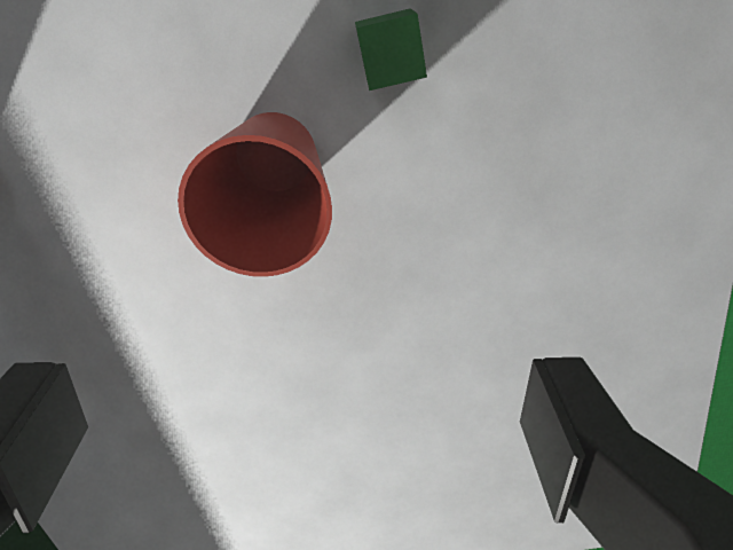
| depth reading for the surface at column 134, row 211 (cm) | 39.4 |
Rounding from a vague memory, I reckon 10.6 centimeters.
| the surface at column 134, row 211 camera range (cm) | 39.4 |
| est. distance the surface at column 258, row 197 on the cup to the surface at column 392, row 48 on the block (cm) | 13.1 |
